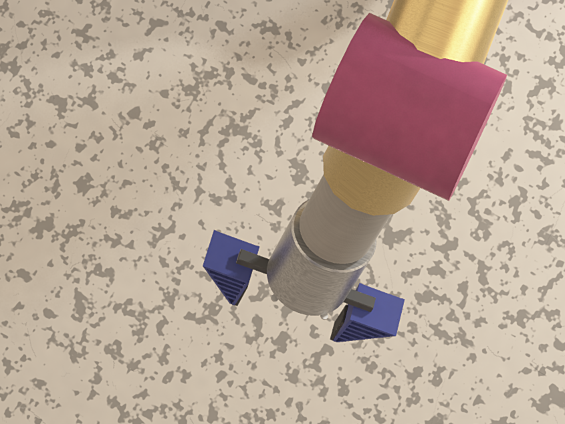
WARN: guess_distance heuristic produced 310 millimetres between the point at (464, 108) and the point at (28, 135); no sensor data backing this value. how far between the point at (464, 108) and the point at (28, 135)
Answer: Approximately 740 millimetres.
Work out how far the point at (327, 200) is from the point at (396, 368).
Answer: Approximately 539 millimetres.
